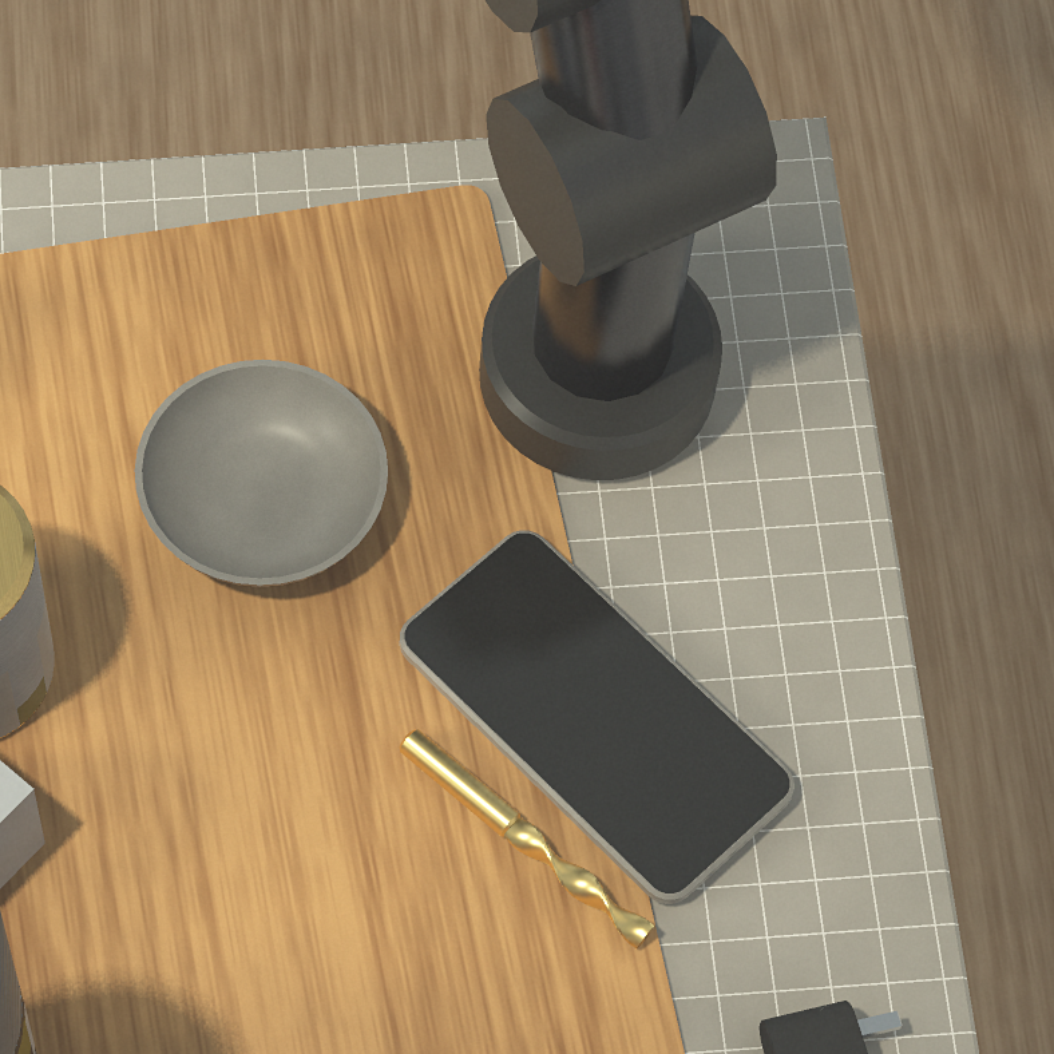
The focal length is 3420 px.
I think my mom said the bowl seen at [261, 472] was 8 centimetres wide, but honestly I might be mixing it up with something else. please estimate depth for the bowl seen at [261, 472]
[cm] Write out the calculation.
Actual size ≈ 10.0 cm
Edge pixels: (176, 556), (345, 388)
Size in pixels = √((345 − 176)² + (556 − 388)²) = 238 px
Distance = focal length × actual size / size in pixels = 3420 × 10.0 / 238 = 143.7 cm
